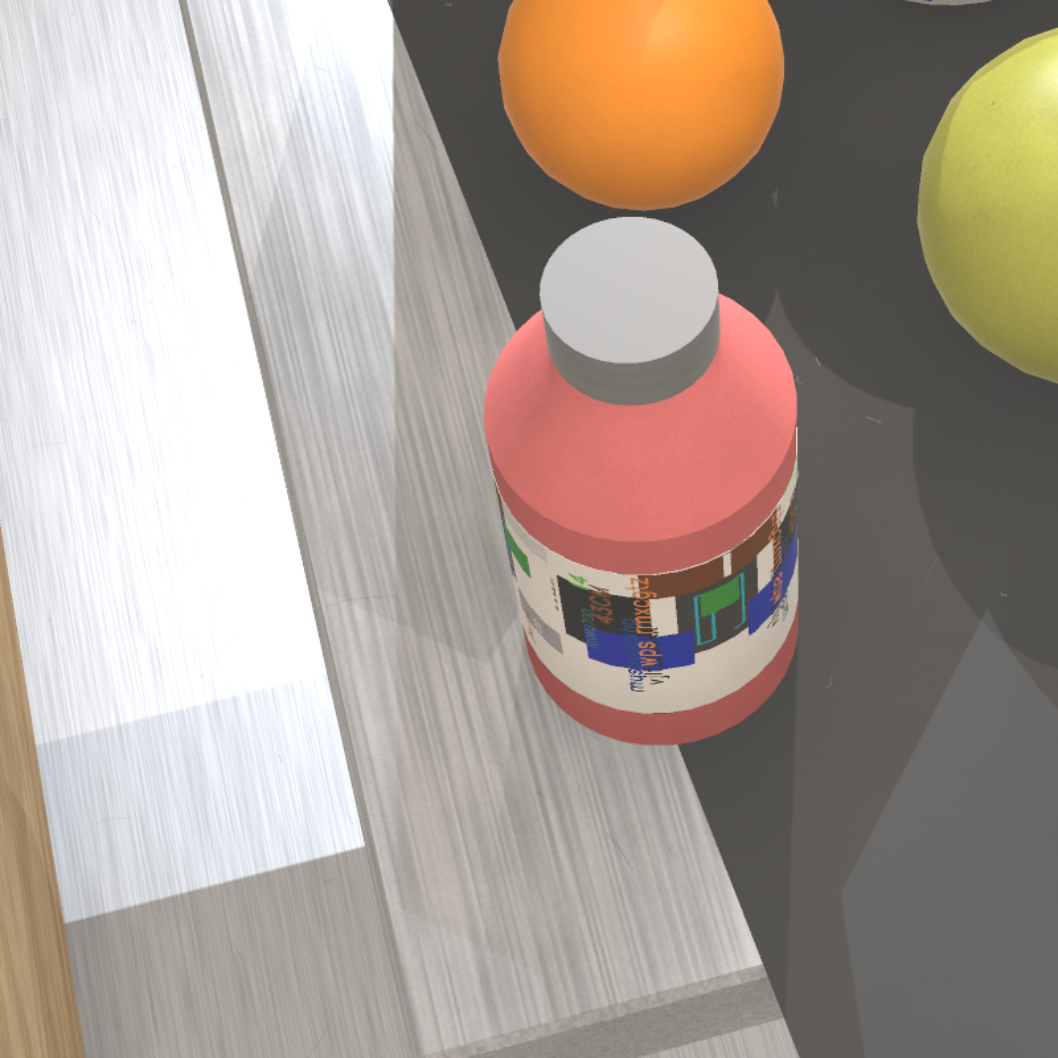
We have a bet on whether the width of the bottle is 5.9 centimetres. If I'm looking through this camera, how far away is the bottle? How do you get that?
Real size ≈ 5.4 cm
Endpoints: (495, 482), (797, 479)
Size in the image = √((797 - 495)² + (482 - 479)²) = 302 px
Focal length ≈ 2730 px
Distance from the camera = focal length · real size / size in the image = 2730 · 5.4 / 302 = 48.8 cm
